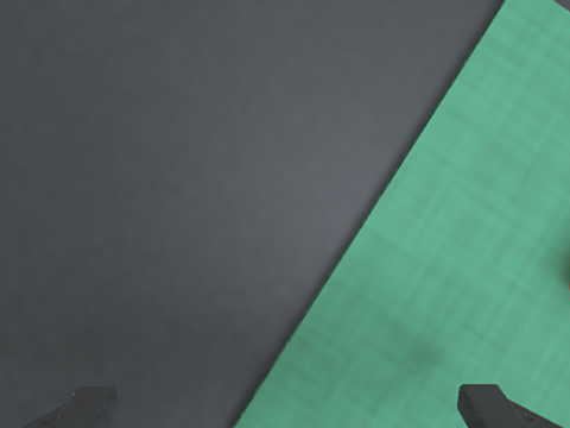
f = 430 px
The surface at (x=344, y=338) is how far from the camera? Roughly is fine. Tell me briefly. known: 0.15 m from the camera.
0.15 m from the camera.
